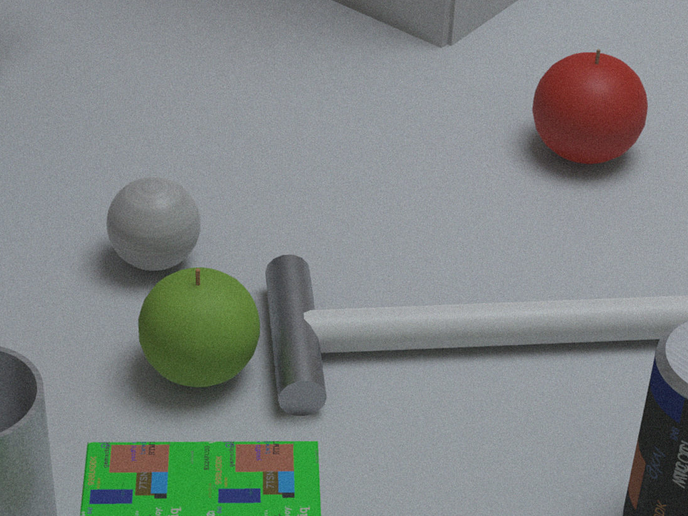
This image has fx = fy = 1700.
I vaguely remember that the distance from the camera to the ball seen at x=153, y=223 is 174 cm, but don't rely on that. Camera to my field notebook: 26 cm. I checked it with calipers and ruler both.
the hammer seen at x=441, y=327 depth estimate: 97 cm
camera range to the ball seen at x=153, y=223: 100 cm
